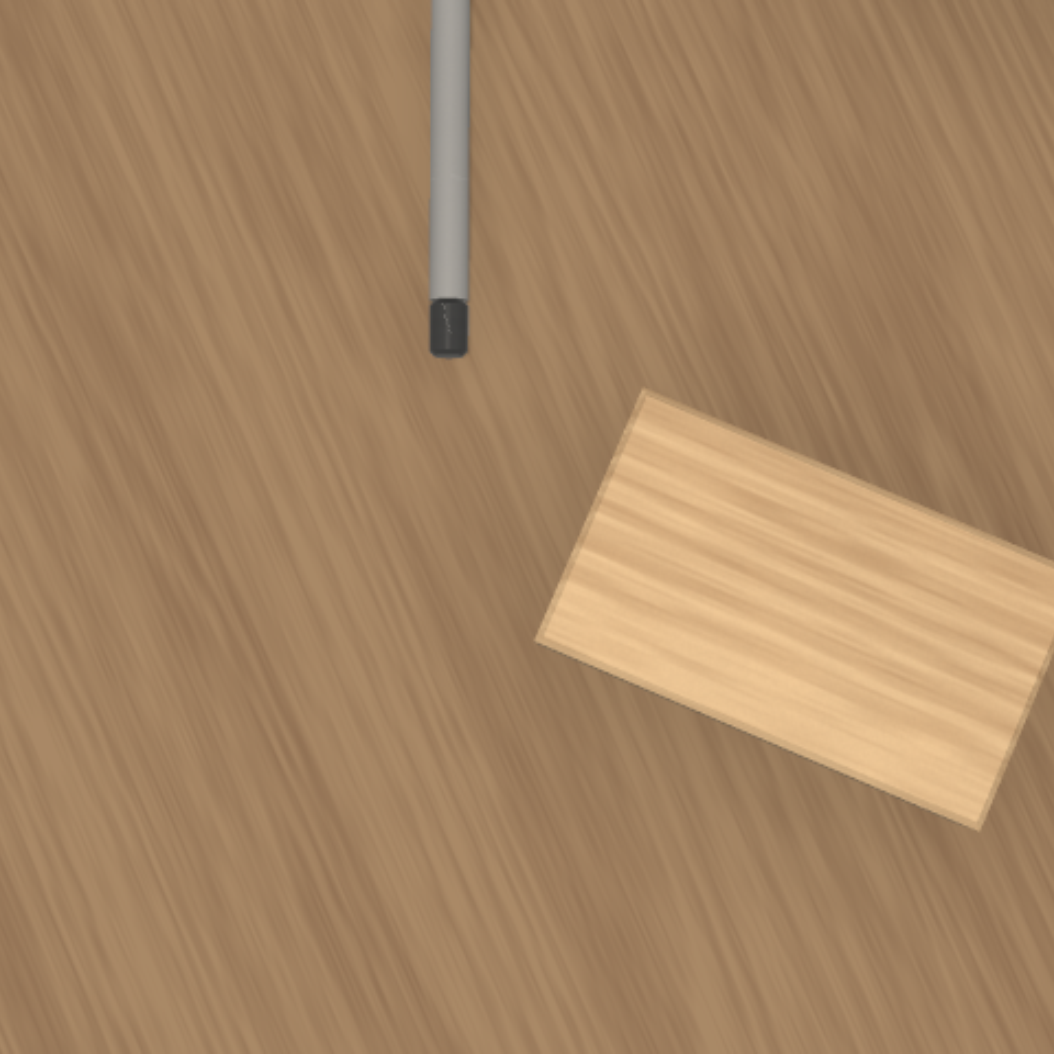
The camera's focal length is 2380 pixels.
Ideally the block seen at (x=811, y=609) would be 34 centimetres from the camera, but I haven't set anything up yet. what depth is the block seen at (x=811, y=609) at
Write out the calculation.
True size ~ 5.2 cm
Edges: (756, 736), (864, 482)
Apparent size = sqrt((864 - 756)**2 + (736 - 482)**2) = 276 px
Depth = focal length * true size / apparent size = 2380 * 5.2 / 276 = 44.8 cm
